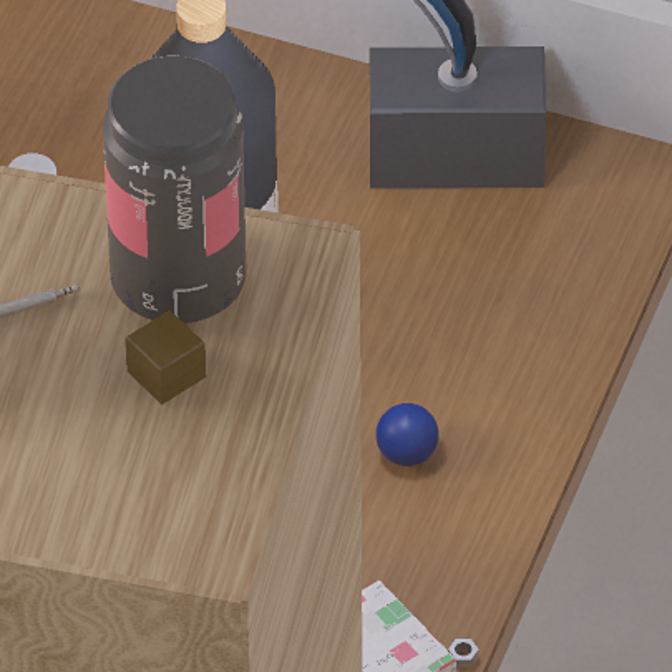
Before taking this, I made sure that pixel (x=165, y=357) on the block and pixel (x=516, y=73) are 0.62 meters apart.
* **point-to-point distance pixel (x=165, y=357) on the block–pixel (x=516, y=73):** 0.62 meters
